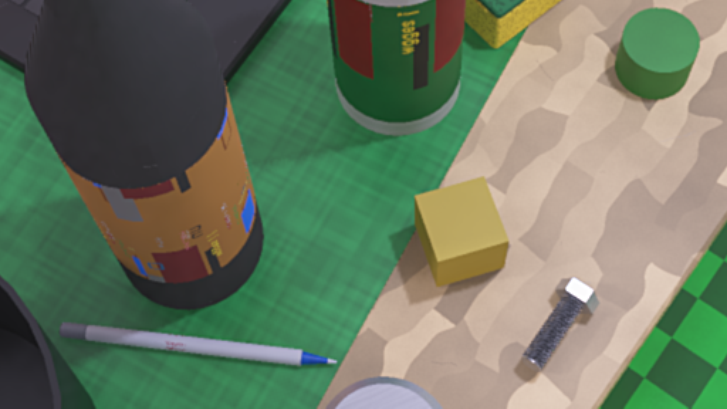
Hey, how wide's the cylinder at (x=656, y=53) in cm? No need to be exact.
~4cm.

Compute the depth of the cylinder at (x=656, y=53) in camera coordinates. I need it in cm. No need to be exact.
~66cm.

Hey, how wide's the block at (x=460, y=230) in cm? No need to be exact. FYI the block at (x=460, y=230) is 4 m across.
It looks closer to 4cm, so I'd double-check that 4 m.

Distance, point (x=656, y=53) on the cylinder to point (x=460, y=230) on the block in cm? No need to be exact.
~15cm.

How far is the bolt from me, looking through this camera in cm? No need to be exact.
~61cm.

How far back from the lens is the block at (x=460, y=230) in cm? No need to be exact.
~61cm.

